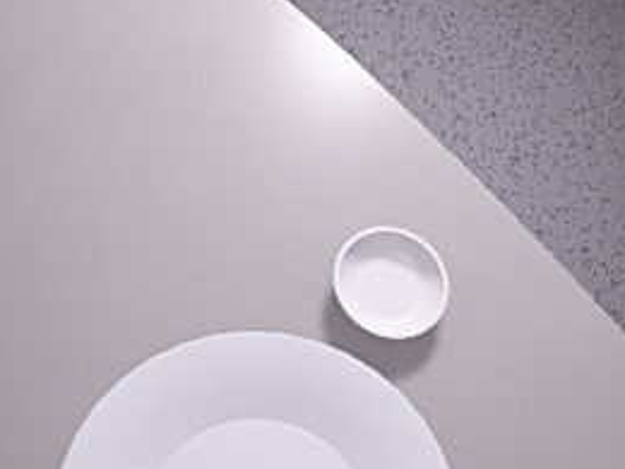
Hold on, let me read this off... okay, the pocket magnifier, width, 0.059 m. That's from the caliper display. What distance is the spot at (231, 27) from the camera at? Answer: 0.563 m.
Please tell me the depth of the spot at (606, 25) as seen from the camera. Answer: 1.849 m.
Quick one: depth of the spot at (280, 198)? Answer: 0.501 m.
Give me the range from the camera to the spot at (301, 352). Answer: 0.434 m.
